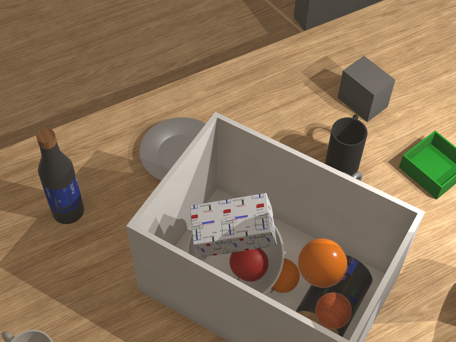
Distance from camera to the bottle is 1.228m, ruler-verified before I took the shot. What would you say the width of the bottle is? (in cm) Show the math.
Depth = 122.8 cm (given)
Edge pixels: (40, 180), (74, 171)
Size in the image = √((74 - 40)² + (180 - 171)²) = 35 px
Focal length ≈ 780 px
Actual size = depth × size in the image / focal length = 122.8 × 35 / 780 = 5.5 cm
